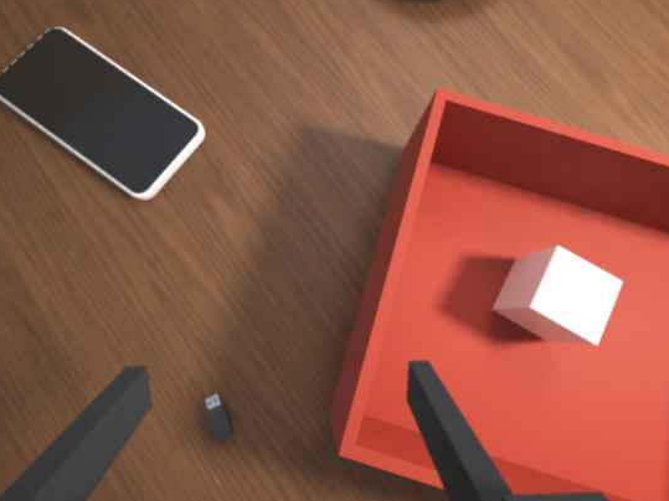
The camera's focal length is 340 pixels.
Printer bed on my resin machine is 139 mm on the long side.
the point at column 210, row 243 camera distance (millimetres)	231
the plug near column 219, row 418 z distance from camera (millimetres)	202
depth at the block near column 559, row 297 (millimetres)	195
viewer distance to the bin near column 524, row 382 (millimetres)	225
